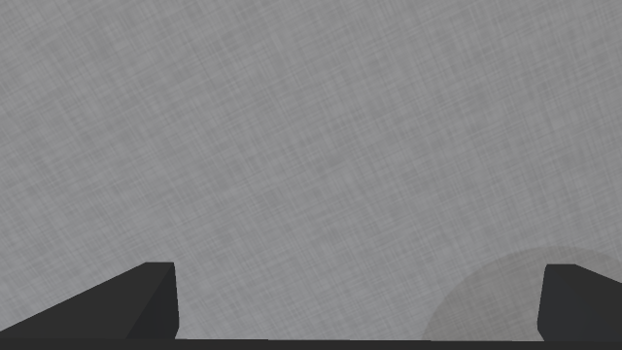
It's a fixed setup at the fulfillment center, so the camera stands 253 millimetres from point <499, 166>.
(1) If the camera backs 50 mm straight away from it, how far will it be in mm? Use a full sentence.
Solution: It works out to 303 mm.
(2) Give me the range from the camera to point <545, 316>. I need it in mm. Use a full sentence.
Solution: The depth at point <545, 316> is 120 mm.
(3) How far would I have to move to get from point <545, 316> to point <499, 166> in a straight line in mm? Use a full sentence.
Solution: The straight-line distance between point <545, 316> and point <499, 166> is 143 mm.
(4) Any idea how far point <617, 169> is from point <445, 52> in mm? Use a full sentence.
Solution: Measured point to point, point <617, 169> and point <445, 52> are 101 mm apart.
